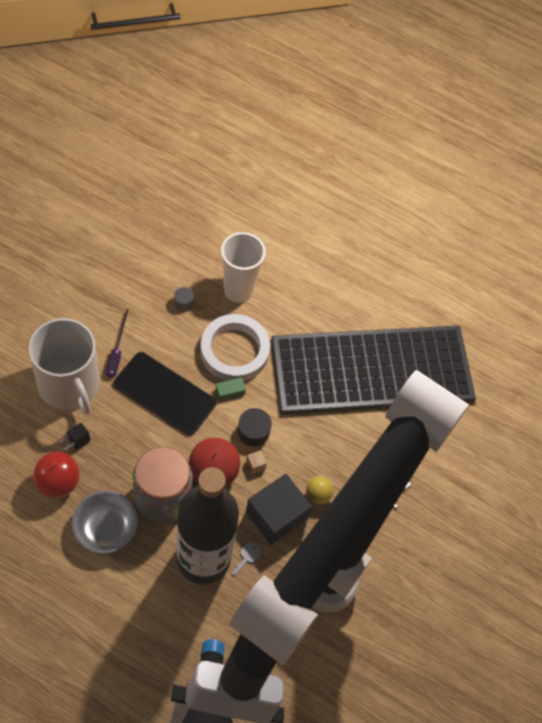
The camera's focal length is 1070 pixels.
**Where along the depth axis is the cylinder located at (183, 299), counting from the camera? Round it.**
164cm

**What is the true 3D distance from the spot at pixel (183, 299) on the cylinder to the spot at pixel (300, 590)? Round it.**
67cm

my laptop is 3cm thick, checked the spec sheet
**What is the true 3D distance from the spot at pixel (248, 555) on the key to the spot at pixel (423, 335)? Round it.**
45cm

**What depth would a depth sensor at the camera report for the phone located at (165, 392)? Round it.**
159cm

